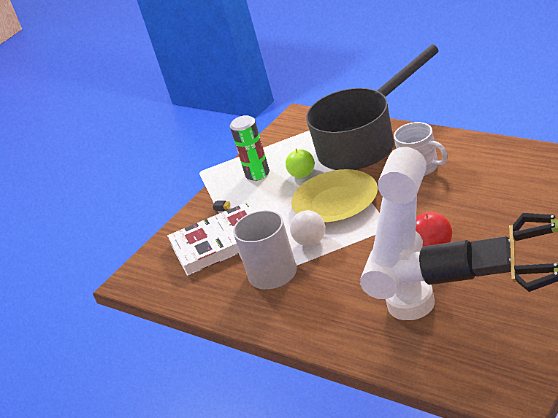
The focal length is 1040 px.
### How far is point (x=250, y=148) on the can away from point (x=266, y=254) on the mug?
I'd say 0.36 m.

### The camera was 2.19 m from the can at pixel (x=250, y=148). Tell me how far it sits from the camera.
You said it's 2.19 m.

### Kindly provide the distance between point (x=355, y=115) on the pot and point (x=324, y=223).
0.4 m

